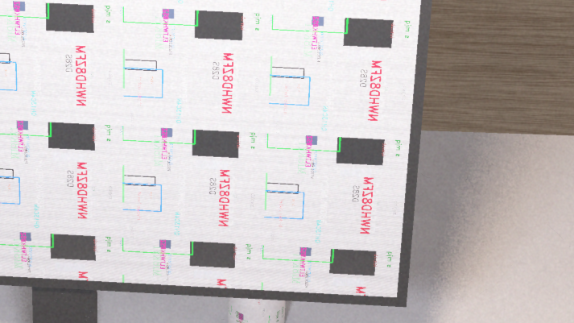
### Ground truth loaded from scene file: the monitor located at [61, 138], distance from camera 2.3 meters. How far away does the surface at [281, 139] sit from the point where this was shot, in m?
2.29 meters

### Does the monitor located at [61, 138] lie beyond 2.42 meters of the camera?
nope

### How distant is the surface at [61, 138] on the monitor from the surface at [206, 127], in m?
0.12 meters

